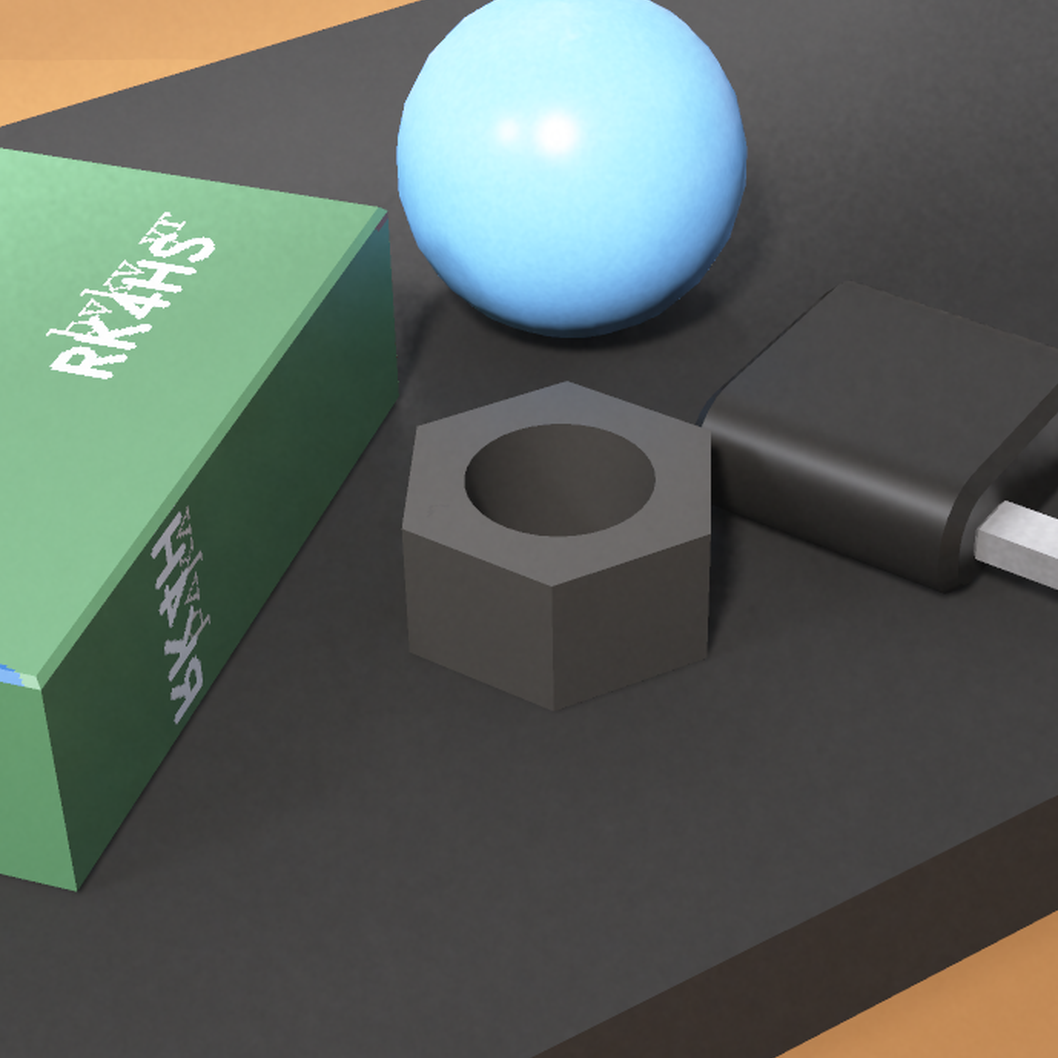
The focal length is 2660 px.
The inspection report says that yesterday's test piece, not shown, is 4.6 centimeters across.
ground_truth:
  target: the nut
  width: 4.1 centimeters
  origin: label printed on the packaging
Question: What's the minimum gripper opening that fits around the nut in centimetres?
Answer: 4.1 centimeters.

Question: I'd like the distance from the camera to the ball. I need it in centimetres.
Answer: Roughly 39.2 centimeters.

